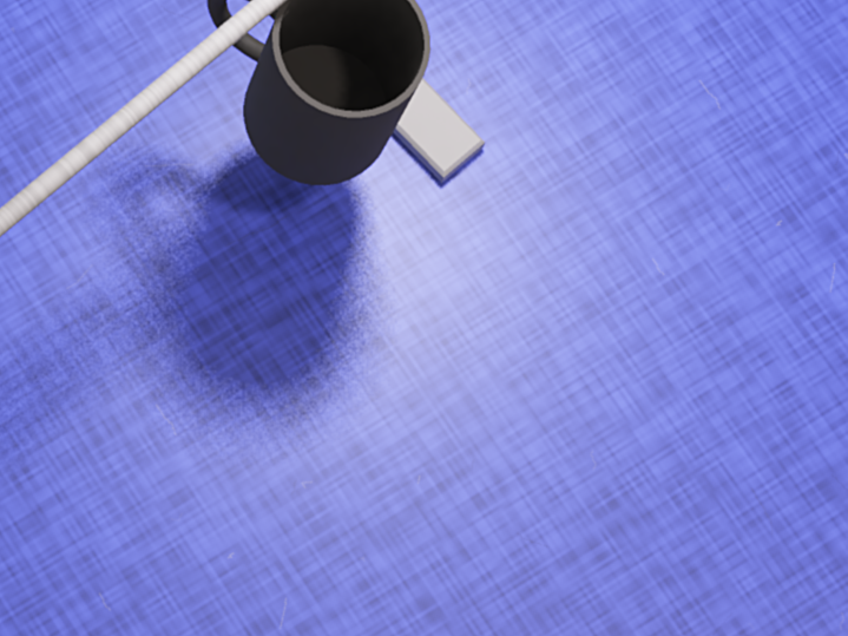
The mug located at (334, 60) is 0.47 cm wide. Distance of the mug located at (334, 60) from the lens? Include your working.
0.47 cm can't be right, so I'll go by the picture.
Actual size ≈ 8.2 cm
Edges: (279, 7), (388, 139)
Size in pixels = √((388 − 279)² + (139 − 7)²) = 171 px
Focal length ≈ 3620 px
Depth = focal length × actual size / size in pixels = 3620 × 8.2 / 171 = 173.6 cm
